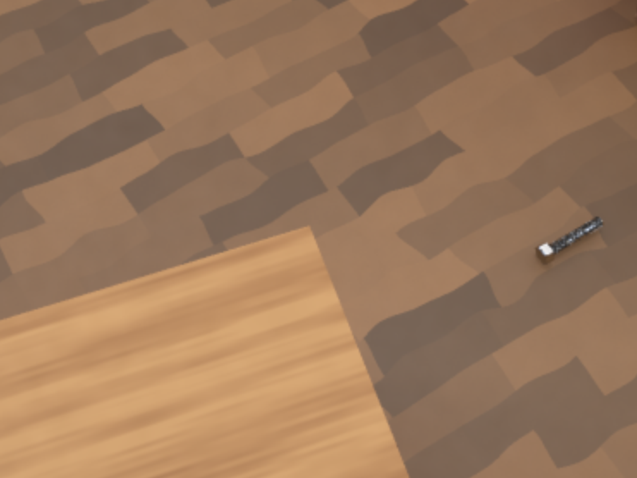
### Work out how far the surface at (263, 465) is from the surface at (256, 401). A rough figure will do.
1 cm

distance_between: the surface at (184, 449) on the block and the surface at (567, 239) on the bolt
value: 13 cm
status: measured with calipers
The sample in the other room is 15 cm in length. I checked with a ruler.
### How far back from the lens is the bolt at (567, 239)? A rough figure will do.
26 cm

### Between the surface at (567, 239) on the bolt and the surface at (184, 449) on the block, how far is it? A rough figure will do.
13 cm

